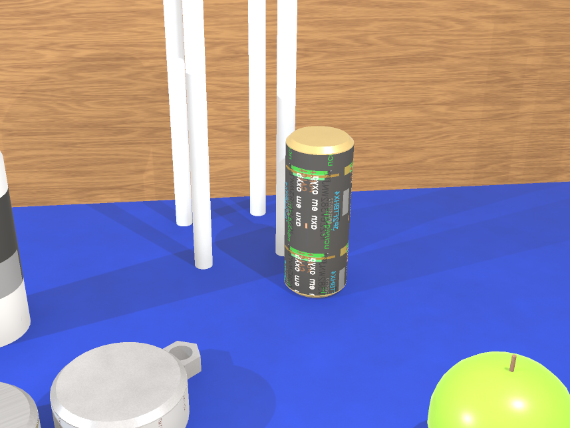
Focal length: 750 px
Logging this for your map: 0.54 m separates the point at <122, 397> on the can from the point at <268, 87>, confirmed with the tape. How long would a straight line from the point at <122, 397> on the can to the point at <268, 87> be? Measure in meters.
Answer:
0.54
